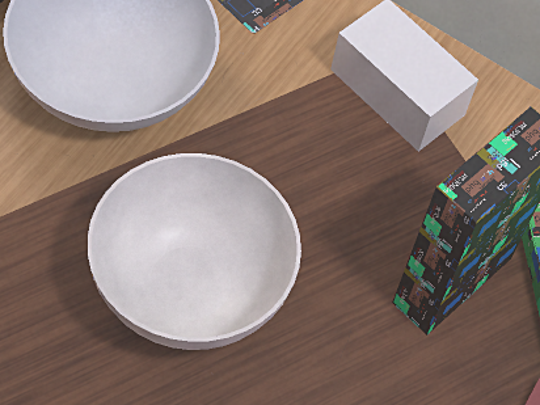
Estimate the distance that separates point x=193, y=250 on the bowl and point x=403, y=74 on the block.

22.5cm

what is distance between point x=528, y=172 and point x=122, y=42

40.4cm

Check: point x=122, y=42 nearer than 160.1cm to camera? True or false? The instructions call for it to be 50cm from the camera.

true

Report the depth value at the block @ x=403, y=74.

124.2cm

